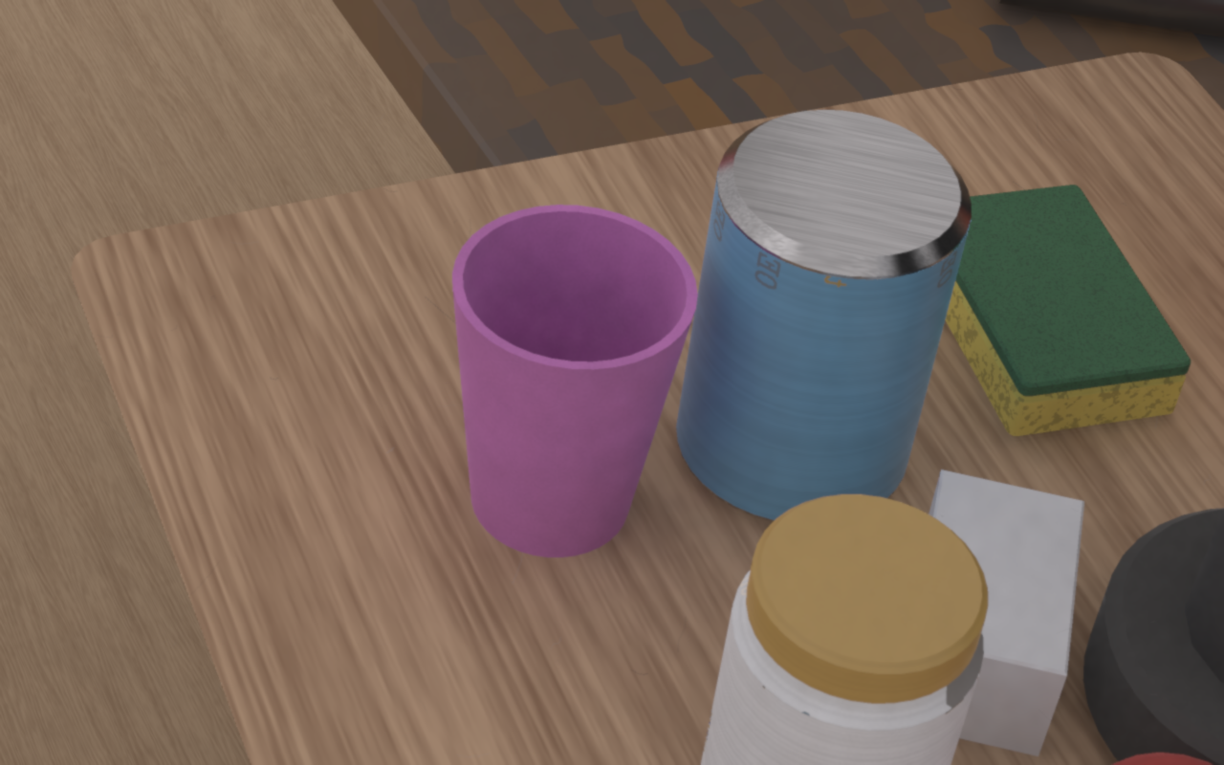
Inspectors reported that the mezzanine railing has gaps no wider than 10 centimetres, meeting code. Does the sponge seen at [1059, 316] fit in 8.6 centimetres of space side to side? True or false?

True

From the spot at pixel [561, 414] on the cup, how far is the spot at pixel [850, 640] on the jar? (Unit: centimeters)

Looks like 13.6 centimetres.

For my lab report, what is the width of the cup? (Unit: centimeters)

6.1 centimetres wide.

